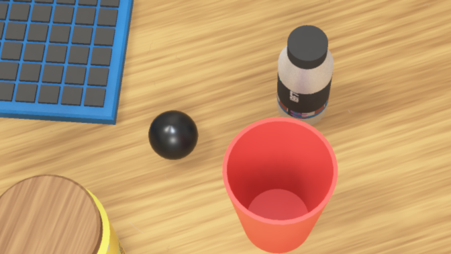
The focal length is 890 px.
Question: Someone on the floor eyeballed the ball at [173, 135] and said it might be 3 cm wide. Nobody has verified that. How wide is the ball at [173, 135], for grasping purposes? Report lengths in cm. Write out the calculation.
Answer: Depth: about 70.2 cm
Edge pixels: (148, 135), (197, 135)
Apparent size = 197 - 148 = 49 px
Actual size = depth * apparent size / focal length = 70.2 * 49 / 890 = 3.9 cm
